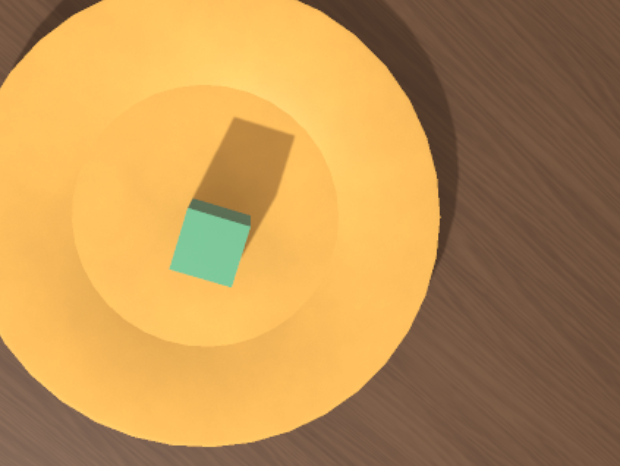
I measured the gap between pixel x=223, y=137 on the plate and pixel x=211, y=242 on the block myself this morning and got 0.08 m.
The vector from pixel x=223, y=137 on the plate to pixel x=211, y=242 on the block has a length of 0.08 m.
